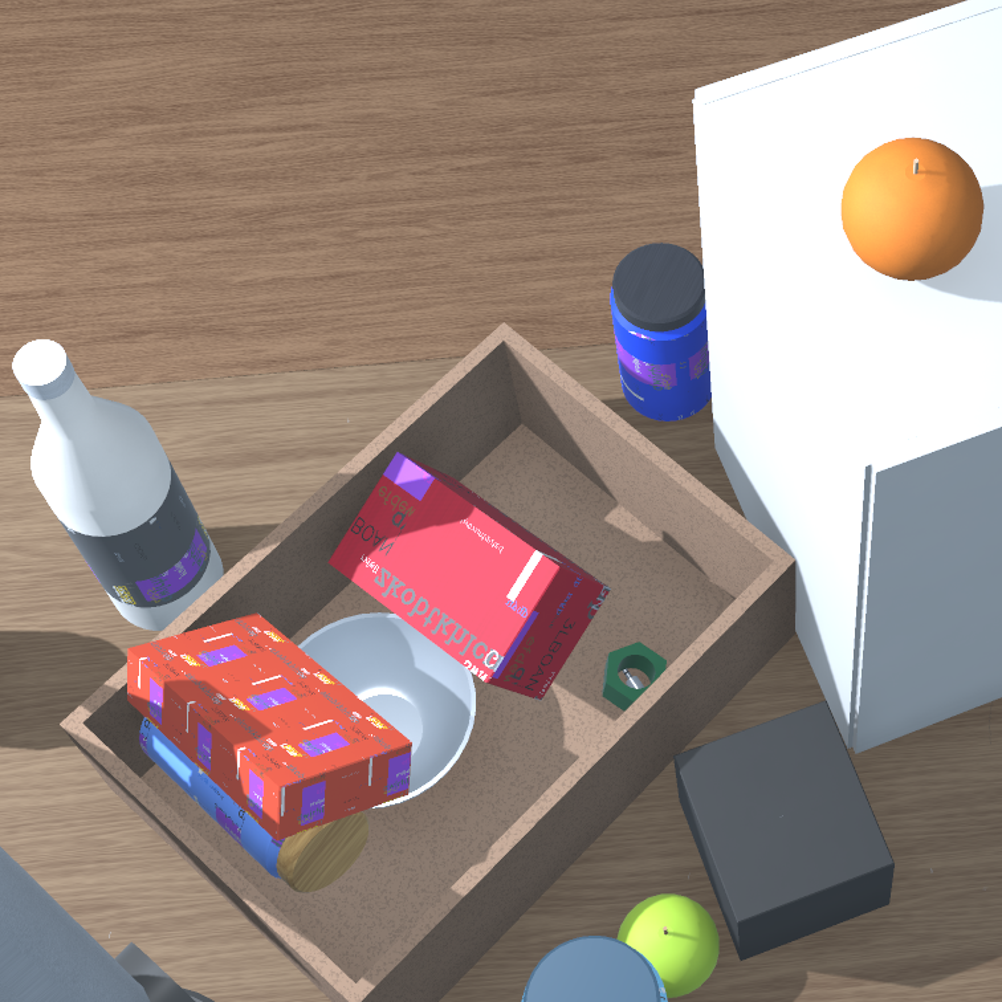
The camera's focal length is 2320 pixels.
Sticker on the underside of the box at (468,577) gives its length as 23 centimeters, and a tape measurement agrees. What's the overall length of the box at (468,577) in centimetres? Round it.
23 centimeters.
